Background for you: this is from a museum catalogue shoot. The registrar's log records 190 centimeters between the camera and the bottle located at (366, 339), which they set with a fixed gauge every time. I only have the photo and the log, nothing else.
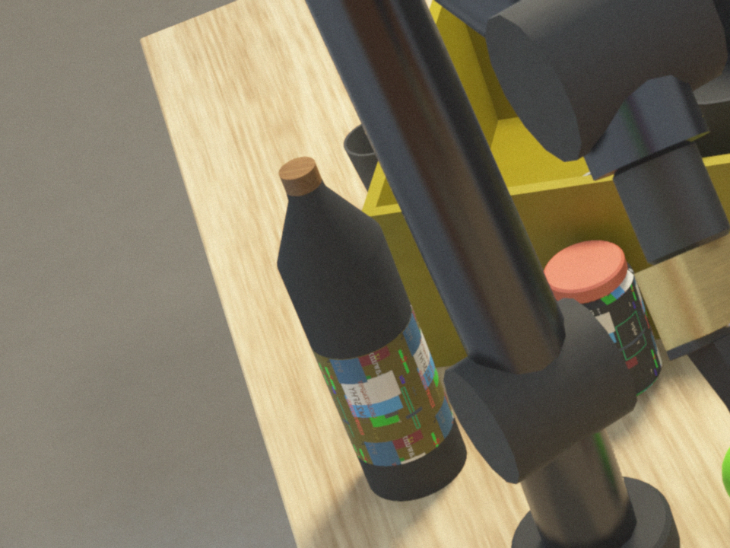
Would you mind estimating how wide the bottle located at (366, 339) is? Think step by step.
Distance from the camera = 190.0 cm (as stated)
Edge pixels: (311, 348), (411, 306)
Span in the image = sqrt((411 - 311)**2 + (348 - 306)**2) = 108 px
Focal length ~ 2400 px
True span = distance from the camera * span in the image / focal length = 190.0 * 108 / 2400 = 8.6 cm
